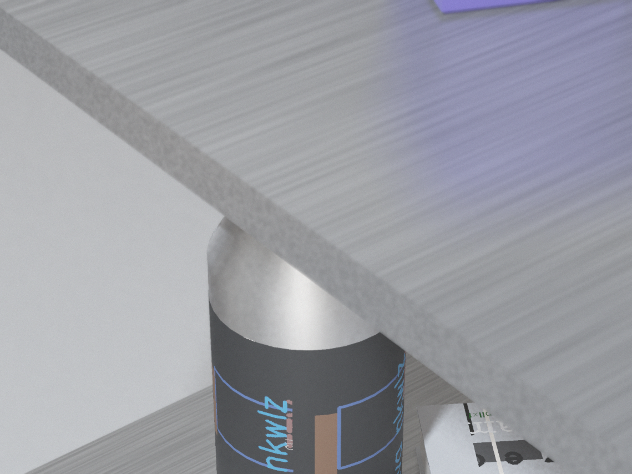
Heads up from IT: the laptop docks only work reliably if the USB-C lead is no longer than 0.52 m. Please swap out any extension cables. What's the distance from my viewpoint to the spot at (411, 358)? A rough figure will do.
0.64 m.
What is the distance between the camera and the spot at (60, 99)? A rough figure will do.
1.3 m.
